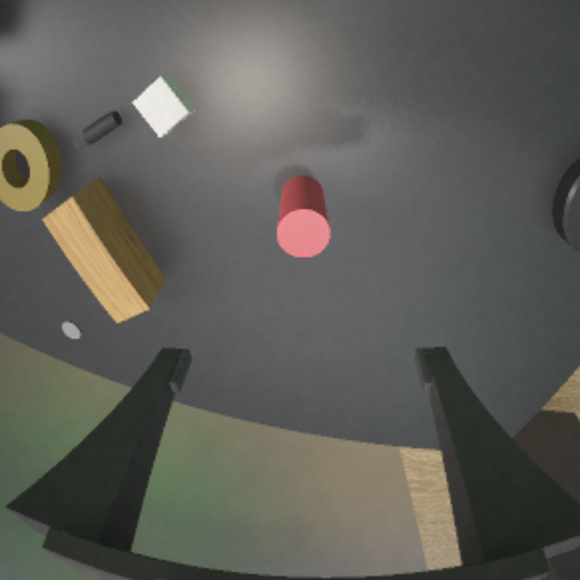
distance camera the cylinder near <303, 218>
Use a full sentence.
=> The camera sees the cylinder near <303, 218> at a depth of 7.9 inches.
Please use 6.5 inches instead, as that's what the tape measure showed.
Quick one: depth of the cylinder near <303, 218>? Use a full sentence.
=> The distance between the lens and the cylinder near <303, 218> is 6.5 inches.
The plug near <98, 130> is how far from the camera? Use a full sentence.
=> The distance from the camera to the plug near <98, 130> is 7.2 inches.
